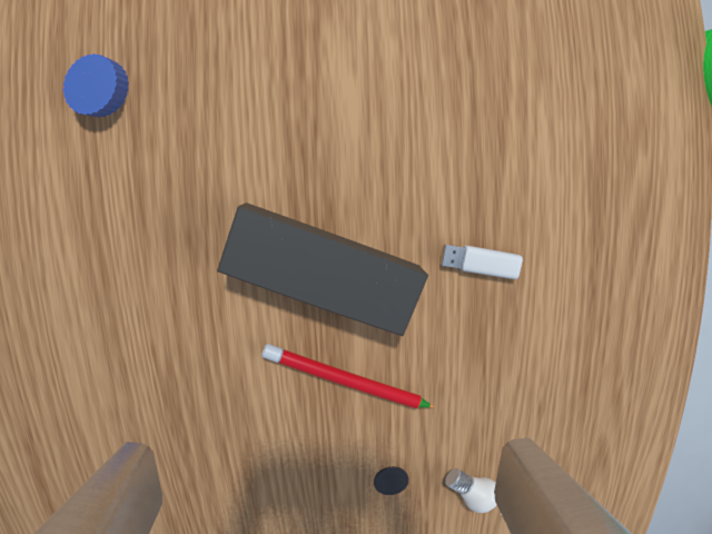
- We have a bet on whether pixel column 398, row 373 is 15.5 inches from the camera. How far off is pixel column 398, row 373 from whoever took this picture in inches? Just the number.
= 11.3
